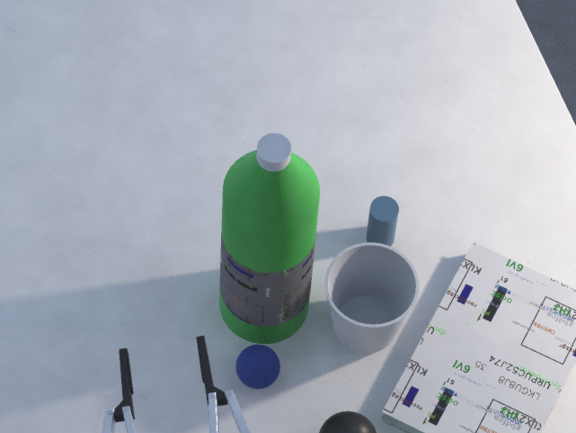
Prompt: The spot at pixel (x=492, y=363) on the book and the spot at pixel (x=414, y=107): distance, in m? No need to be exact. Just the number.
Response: 0.3

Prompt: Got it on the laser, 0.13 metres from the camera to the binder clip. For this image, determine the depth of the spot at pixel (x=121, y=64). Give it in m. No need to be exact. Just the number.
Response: 2.7

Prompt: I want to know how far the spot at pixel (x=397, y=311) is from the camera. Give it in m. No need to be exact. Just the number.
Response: 2.5

